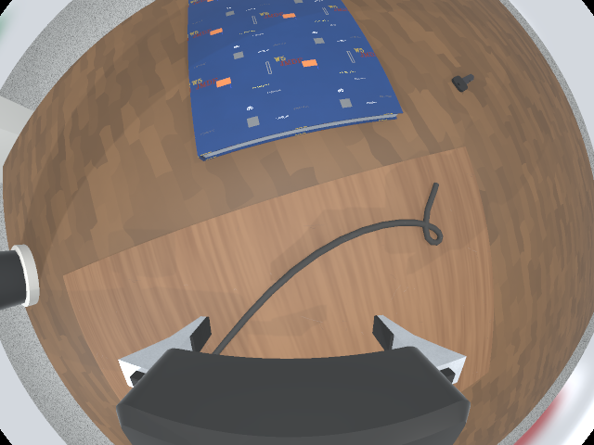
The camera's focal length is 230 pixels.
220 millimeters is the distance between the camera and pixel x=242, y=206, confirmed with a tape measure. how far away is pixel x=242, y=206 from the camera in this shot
220 millimeters.
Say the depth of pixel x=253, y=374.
58 millimeters.
